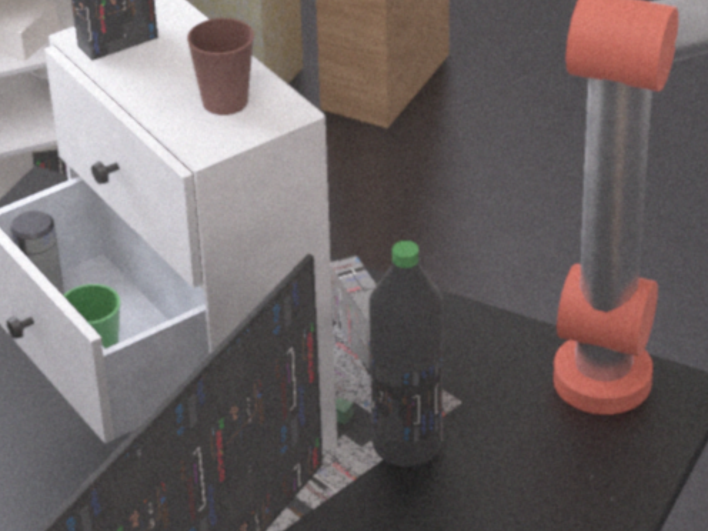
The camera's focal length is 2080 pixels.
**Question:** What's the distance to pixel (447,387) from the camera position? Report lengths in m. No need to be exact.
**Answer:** 2.7 metres.

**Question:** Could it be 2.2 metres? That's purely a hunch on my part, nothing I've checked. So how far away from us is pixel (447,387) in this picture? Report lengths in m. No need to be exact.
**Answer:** 2.7 metres.

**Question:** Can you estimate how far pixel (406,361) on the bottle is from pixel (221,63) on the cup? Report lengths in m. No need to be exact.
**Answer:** 0.4 metres.

